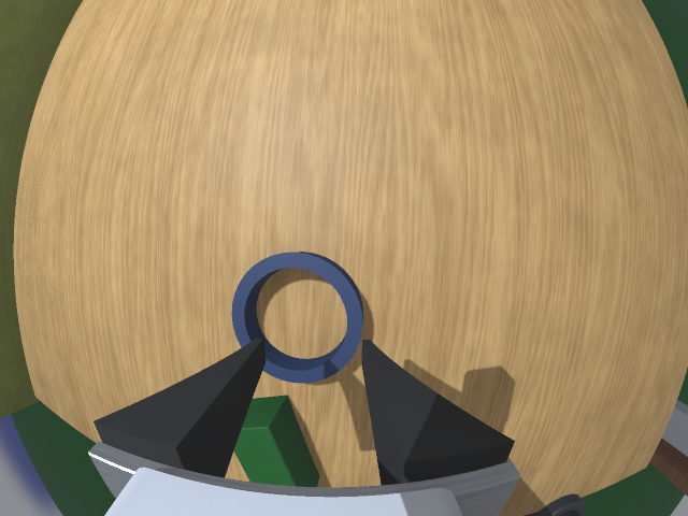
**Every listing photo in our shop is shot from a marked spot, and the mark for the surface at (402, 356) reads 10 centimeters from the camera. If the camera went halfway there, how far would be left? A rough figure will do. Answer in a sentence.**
That would be 5 centimeters.

